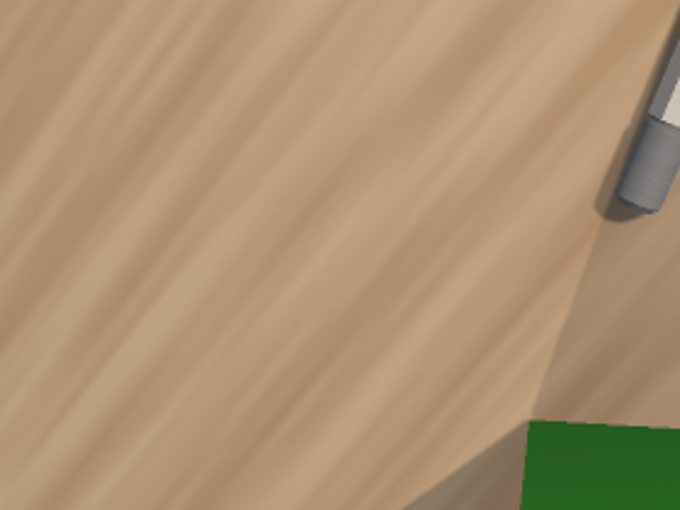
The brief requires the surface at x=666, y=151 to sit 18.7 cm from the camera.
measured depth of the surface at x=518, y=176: 18 cm
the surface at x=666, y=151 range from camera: 16.8 cm
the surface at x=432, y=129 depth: 18.1 cm
